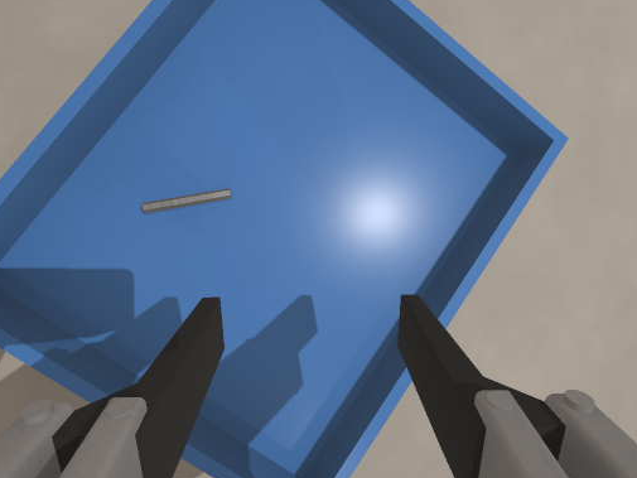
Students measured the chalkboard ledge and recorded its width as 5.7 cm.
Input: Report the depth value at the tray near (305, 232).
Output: 18 cm.
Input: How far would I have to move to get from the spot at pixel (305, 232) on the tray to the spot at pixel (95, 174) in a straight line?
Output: I get 10.4 cm.
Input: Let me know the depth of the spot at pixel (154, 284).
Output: Roughly 16.8 cm.
